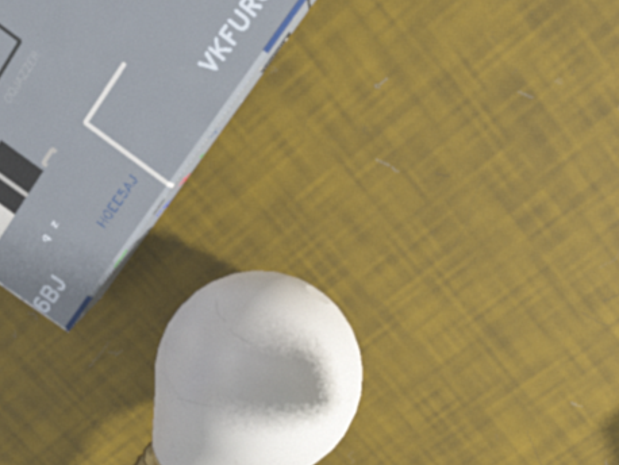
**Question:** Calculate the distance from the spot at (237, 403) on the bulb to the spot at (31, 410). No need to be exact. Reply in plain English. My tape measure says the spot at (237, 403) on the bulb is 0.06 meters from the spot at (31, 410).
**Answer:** As the crow flies, the spot at (237, 403) on the bulb to the spot at (31, 410) is 0.06 meters.

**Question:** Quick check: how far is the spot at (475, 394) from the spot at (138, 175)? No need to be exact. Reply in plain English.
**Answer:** The straight-line distance between the spot at (475, 394) and the spot at (138, 175) is 0.08 meters.

